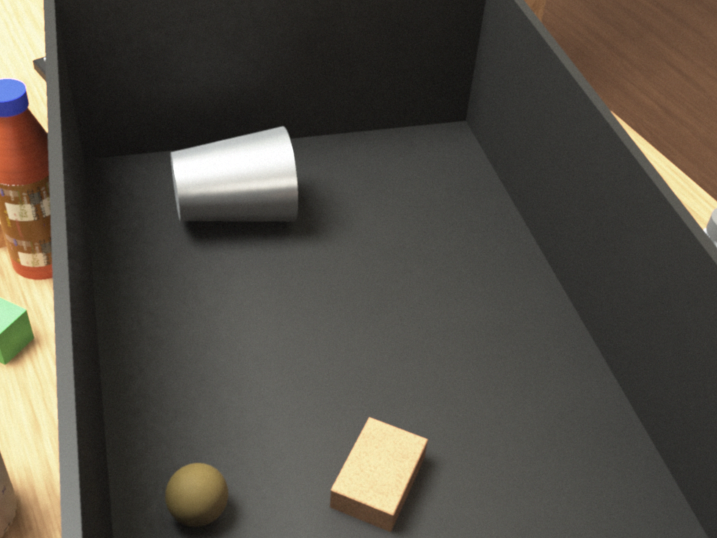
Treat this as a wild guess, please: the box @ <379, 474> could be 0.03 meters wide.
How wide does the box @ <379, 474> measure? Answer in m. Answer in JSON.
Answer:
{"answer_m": 0.05}
